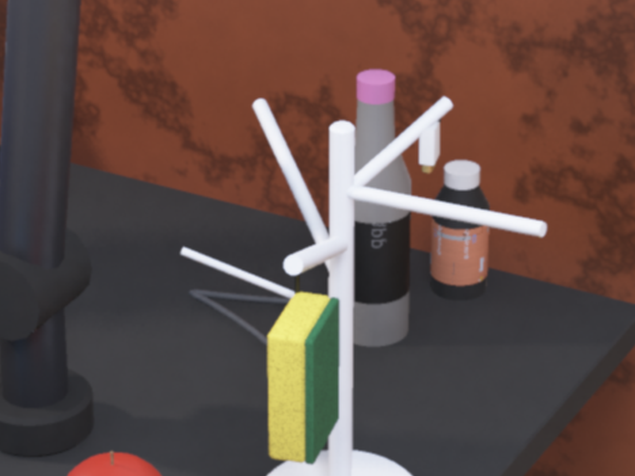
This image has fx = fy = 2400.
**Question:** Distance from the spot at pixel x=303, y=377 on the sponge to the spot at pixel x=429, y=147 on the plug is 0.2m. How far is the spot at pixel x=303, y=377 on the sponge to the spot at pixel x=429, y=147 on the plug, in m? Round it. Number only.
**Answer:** 0.2

